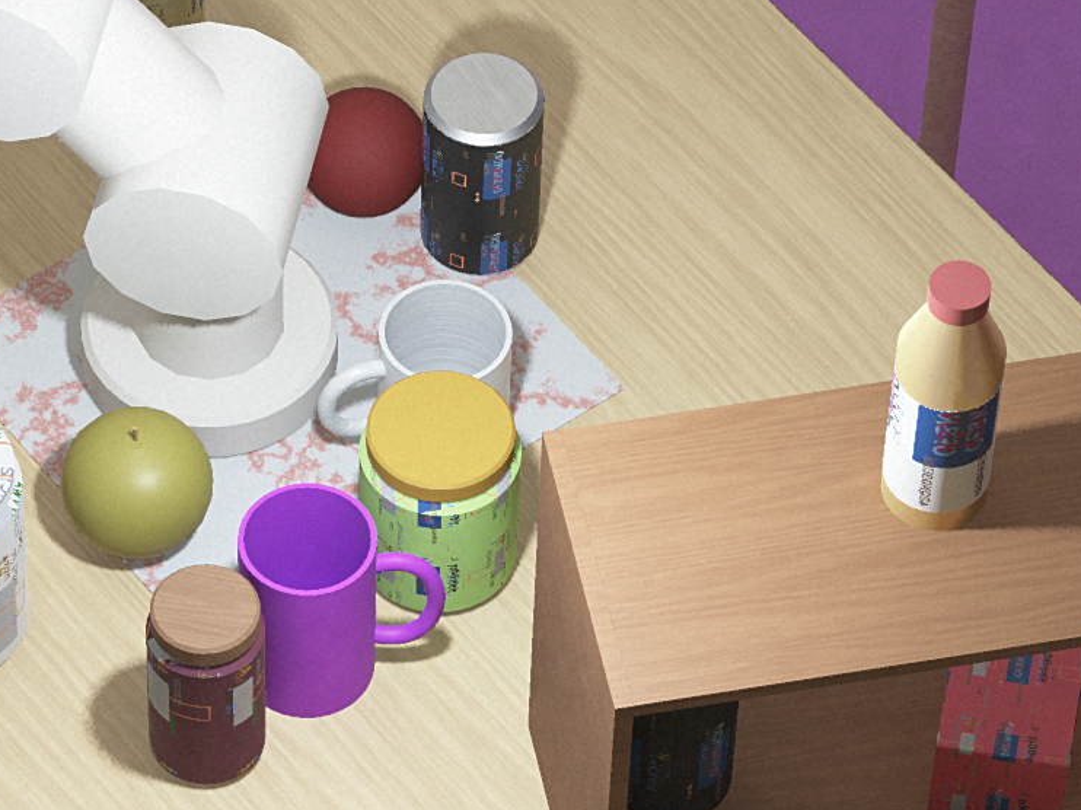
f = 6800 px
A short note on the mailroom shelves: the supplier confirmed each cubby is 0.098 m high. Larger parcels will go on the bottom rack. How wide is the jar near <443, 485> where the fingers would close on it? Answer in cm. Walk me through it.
Distance ≈ 358.9 cm
Opposite edges: (359, 487), (519, 494)
Size in the image = √((519 - 359)² + (494 - 487)²) = 160 px
Real size = distance · size in the image / focal length = 358.9 · 160 / 6800 = 8.4 cm
